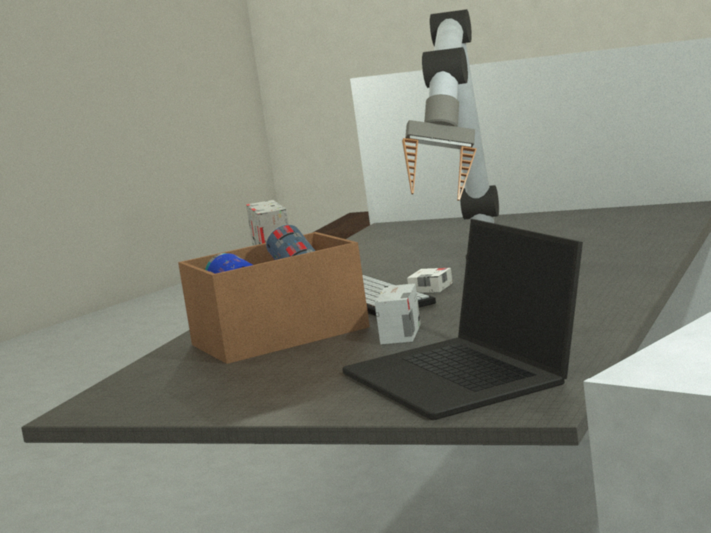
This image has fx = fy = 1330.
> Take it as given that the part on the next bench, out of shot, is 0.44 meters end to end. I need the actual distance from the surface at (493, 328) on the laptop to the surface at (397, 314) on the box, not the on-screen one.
My estimate is 0.23 meters.
